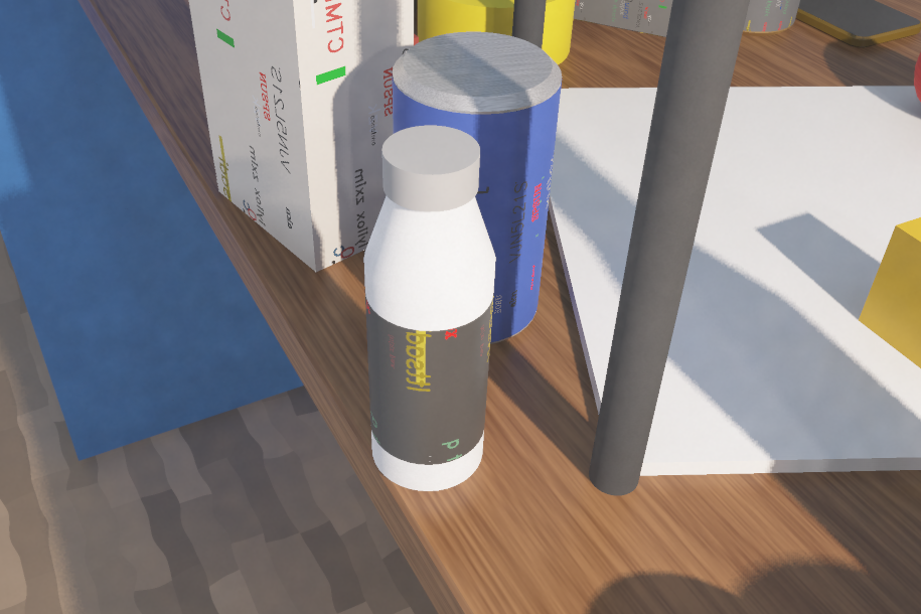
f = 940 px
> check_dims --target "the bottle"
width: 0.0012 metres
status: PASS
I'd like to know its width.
I think there's been a mix-up: it looks like 0.042 metres, not 0.0012 metres.
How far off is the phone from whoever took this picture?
About 0.696 metres.
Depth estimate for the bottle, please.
About 0.298 metres.
